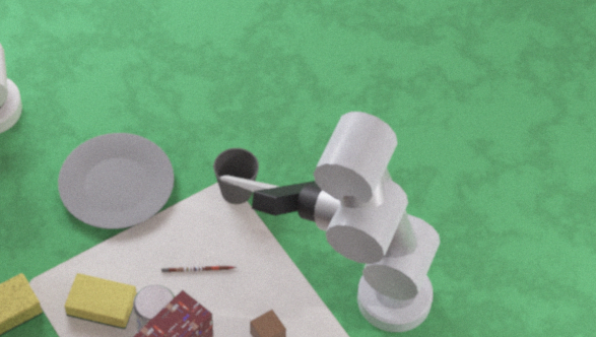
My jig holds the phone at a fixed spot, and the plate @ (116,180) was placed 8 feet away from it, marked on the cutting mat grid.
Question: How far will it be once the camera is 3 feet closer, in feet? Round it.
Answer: It works out to 5 feet.

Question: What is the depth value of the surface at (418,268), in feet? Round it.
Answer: 7 feet from the camera.

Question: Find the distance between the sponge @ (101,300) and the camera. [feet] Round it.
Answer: 7 feet.

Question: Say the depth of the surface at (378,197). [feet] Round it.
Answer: 7 feet from the camera.

